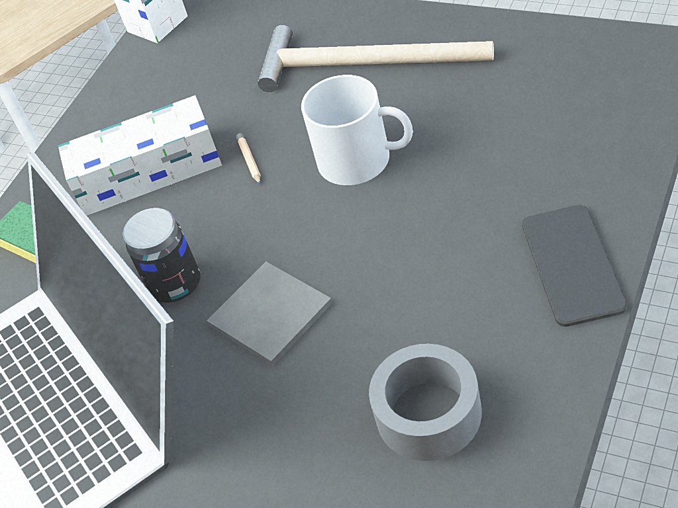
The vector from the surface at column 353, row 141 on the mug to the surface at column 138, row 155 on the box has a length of 27.3 centimeters.
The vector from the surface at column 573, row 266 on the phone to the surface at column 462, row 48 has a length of 38.5 centimeters.
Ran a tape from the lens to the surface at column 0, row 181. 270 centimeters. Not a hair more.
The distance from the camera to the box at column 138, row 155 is 136.2 centimeters.
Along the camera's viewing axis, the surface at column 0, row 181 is 270 centimeters out.
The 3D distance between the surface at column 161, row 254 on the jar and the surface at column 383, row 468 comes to 34.3 centimeters.
